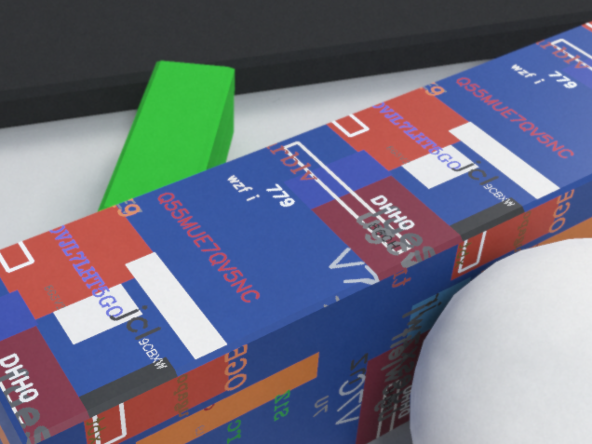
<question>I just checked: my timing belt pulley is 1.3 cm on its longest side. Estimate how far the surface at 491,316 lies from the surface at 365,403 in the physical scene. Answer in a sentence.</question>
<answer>In the real scene, the surface at 365,403 and the surface at 491,316 are separated by 3.9 cm, point to point.</answer>
